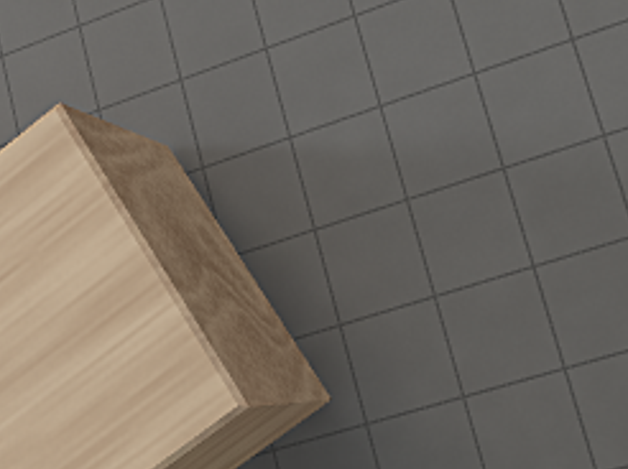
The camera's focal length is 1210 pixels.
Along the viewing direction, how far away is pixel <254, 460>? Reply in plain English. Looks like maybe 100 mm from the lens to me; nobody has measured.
I'd estimate 183 mm.
